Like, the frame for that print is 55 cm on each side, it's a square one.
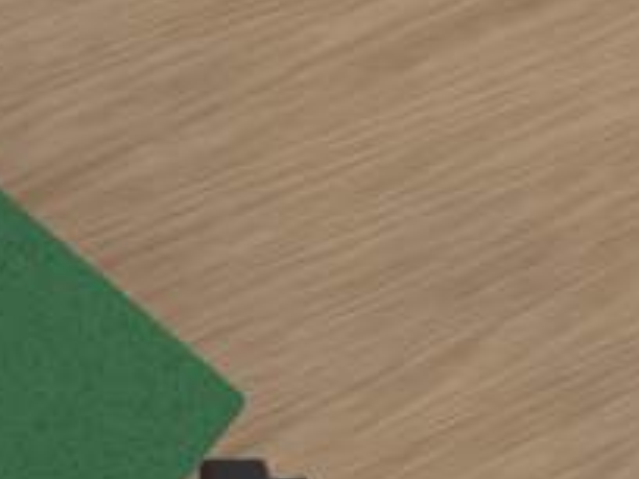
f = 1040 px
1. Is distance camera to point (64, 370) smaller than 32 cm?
yes
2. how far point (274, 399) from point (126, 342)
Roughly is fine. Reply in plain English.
The vector from point (274, 399) to point (126, 342) has a length of 6 cm.
